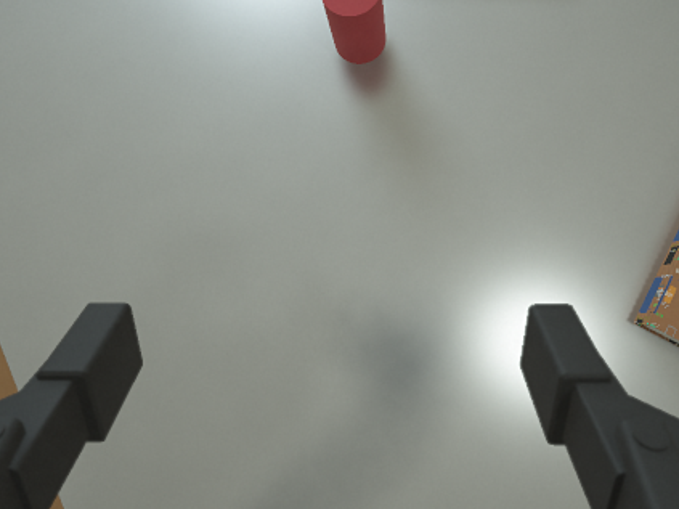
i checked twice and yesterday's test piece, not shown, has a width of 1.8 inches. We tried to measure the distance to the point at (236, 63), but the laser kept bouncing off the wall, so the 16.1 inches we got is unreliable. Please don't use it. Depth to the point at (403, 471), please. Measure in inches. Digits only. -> 15.8
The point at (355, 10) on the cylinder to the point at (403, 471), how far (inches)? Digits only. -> 12.3
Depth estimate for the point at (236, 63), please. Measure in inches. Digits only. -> 17.6
